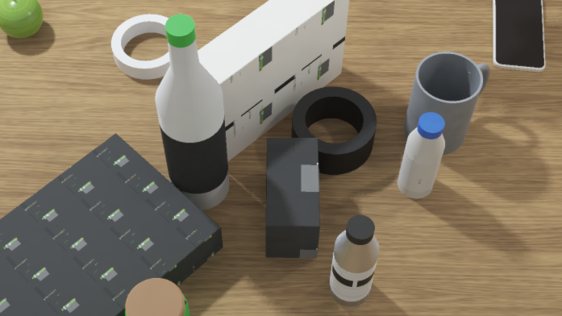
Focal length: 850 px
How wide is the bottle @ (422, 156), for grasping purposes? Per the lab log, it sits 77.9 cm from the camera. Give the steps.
Depth = 77.9 cm (from the question)
Edges: (405, 151), (440, 159)
Apparent span = √((440 − 405)² + (159 − 151)²) = 36 px
Real span = depth × apparent span / focal length = 77.9 × 36 / 850 = 3.3 cm
